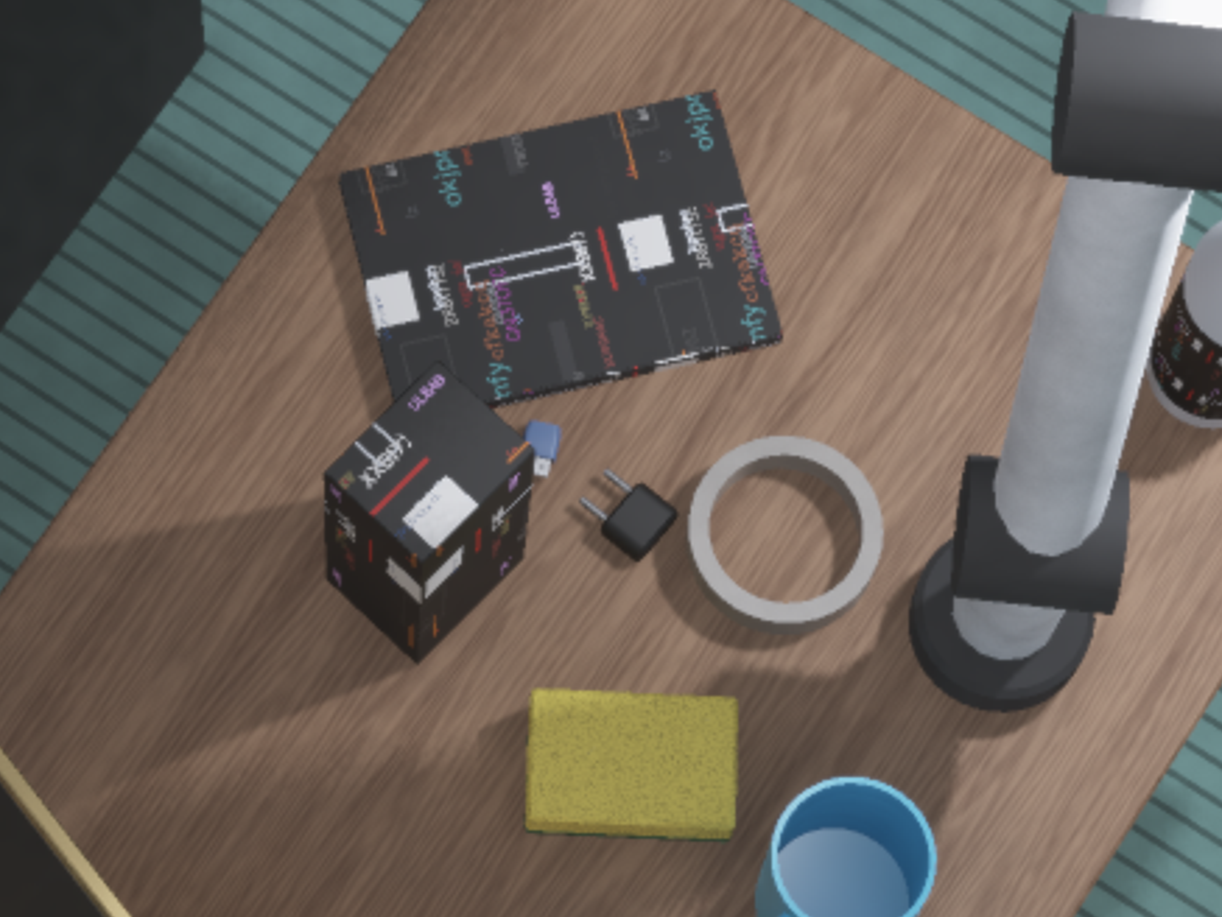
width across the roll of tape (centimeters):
10
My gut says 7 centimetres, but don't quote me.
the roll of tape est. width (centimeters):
10
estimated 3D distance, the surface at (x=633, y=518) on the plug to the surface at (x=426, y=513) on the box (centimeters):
21
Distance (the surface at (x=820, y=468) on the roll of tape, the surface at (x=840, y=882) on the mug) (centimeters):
21
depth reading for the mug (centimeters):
248
